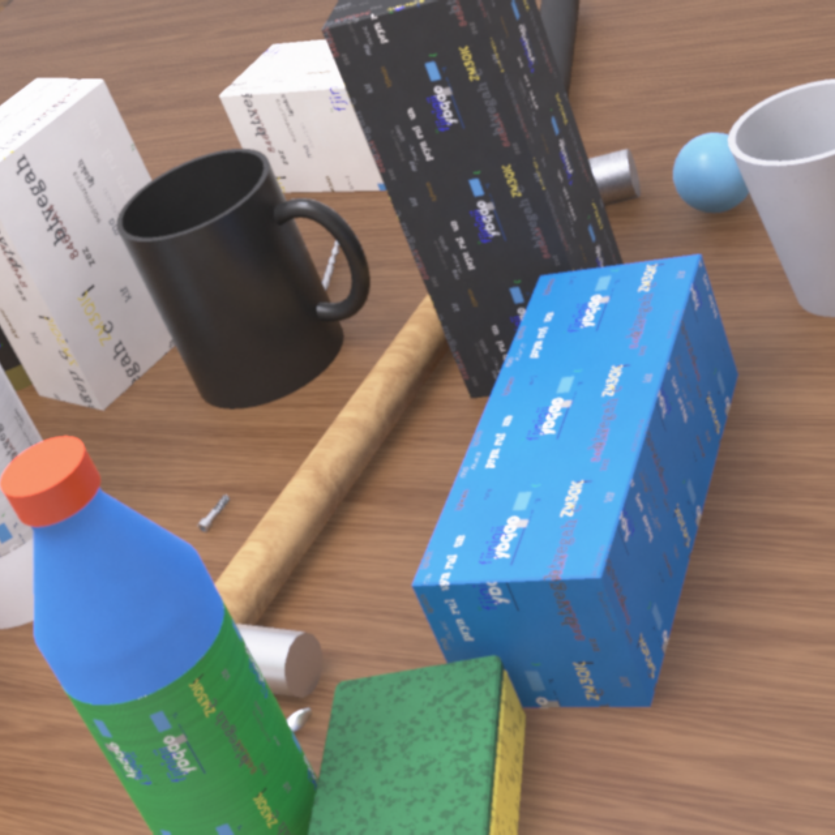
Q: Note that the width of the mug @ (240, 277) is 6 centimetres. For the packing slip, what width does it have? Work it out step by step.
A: Physical span ≈ 6.0 cm (from the question)
Answer: 6.0 cm
